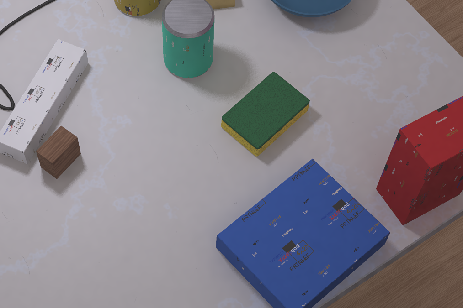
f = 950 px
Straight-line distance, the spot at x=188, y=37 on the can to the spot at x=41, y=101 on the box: 0.23 m.
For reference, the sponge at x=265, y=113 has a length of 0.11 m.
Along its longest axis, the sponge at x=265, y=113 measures 0.11 m.
